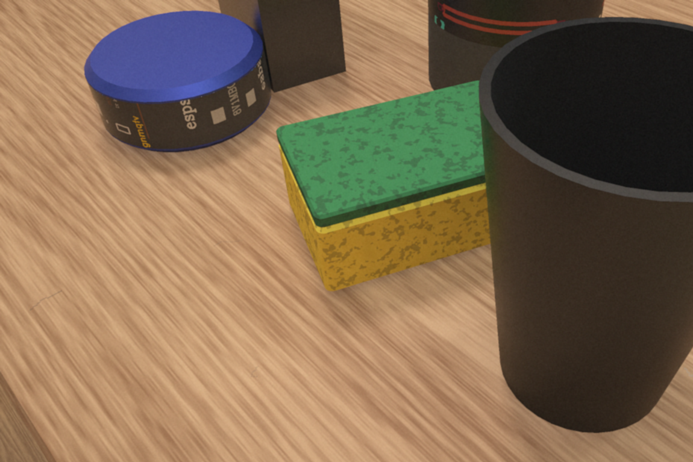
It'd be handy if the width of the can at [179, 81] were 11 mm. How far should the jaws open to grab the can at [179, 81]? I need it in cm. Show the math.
Depth ≈ 33.8 cm
Endpoints: (93, 97), (266, 65)
Apparent size = sqrt((266 - 93)^2 + (97 - 65)^2) = 176 px
Focal length ≈ 710 px
True size = depth * apparent size / focal length = 33.8 * 176 / 710 = 8.4 cm
